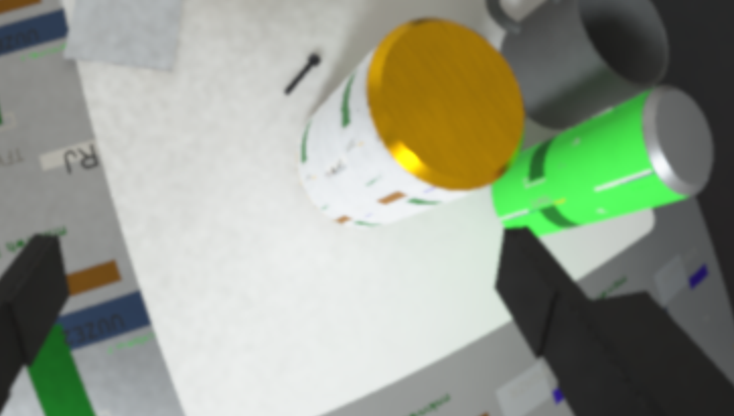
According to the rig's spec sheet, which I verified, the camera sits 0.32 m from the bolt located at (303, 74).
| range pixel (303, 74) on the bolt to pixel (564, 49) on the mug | 0.16 m |
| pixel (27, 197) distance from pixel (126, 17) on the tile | 0.11 m |
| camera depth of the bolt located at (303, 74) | 0.32 m |
